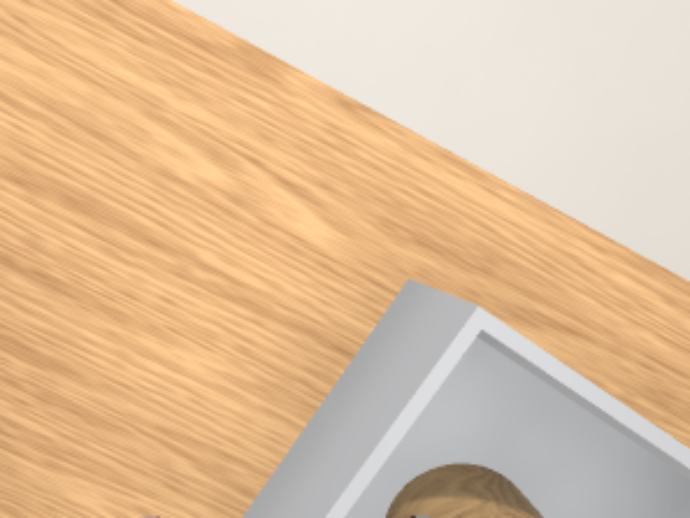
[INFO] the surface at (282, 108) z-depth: 7.1 inches.
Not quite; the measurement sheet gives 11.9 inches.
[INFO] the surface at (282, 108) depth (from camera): 11.9 inches.
